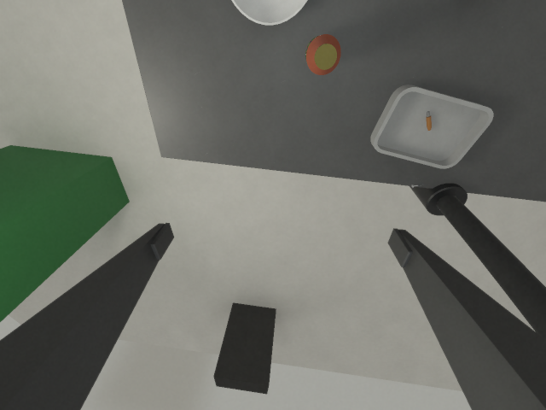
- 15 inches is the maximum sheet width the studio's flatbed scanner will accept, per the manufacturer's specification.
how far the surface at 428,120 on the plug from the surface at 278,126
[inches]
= 12.3
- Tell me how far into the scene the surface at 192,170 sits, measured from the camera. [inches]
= 65.3
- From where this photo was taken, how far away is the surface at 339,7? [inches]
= 14.6
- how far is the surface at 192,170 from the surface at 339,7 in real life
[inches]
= 58.2
